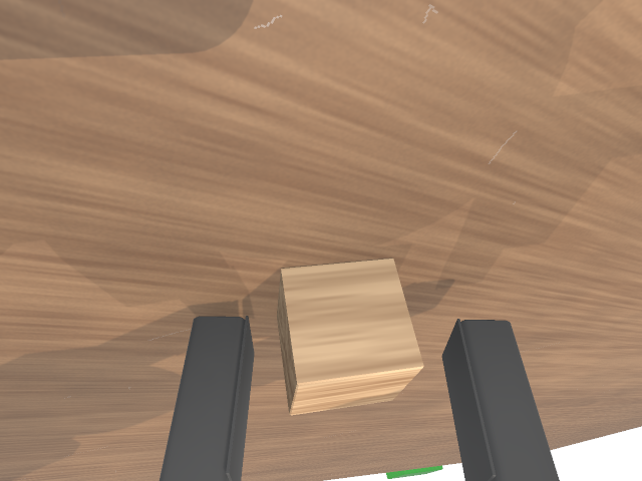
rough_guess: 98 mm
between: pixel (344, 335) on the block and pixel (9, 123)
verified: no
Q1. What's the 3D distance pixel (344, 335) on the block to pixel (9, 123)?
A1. 72 mm

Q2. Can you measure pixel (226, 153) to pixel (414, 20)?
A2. 34 mm

